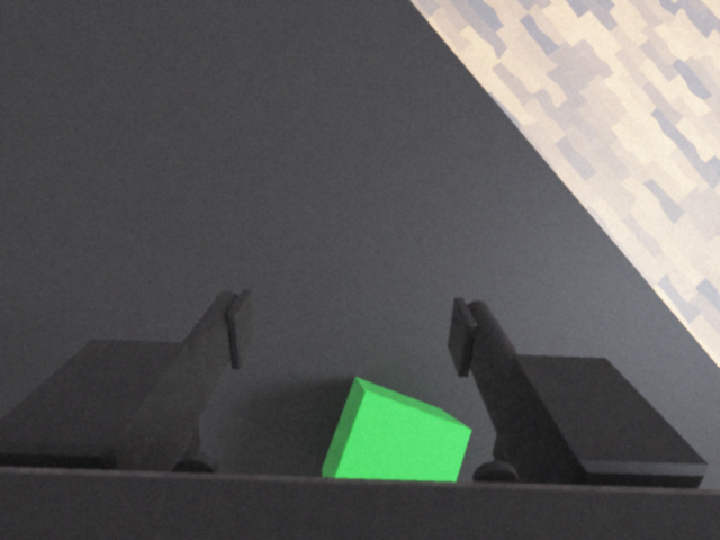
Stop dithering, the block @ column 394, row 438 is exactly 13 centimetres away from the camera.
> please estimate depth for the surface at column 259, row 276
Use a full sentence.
In camera coordinates, the surface at column 259, row 276 has a depth of 17.1 centimetres.
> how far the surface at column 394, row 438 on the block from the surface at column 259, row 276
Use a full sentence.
A straight line from the surface at column 394, row 438 on the block to the surface at column 259, row 276 would be 8.4 centimetres long.
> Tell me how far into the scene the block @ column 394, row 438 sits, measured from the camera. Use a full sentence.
In camera coordinates, the block @ column 394, row 438 has a depth of 13 centimetres.
